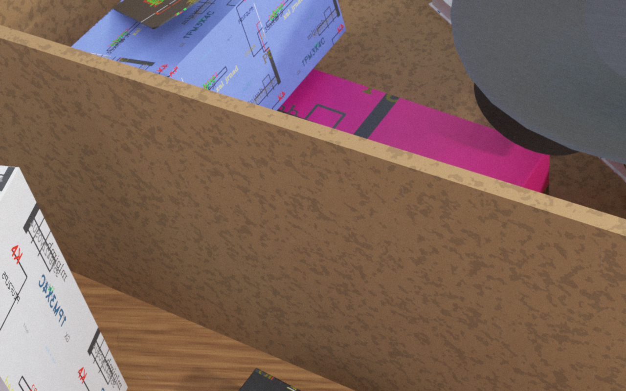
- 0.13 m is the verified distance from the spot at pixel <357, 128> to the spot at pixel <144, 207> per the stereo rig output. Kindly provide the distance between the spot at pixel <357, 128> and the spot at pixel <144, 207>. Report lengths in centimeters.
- 13 cm
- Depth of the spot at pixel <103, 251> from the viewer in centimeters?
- 55.3 cm
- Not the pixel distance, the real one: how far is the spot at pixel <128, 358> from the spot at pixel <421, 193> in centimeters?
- 22.4 cm
